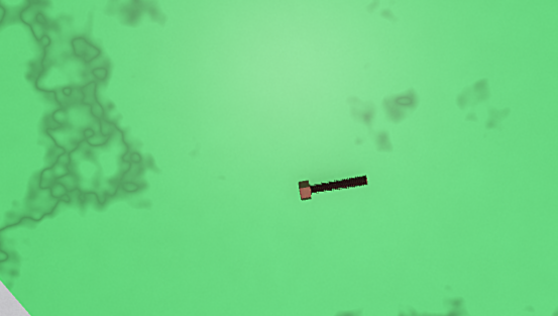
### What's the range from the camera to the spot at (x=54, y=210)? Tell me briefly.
Maybe 8.1 inches.

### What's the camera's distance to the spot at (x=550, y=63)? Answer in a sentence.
The spot at (x=550, y=63) sits about 7.7 inches away.

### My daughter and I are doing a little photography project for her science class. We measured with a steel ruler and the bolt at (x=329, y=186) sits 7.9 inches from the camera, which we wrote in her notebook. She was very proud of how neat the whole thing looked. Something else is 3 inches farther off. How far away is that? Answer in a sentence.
That comes to 10.9 inches.

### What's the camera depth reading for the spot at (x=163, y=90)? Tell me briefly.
Depth: 7.8 inches.

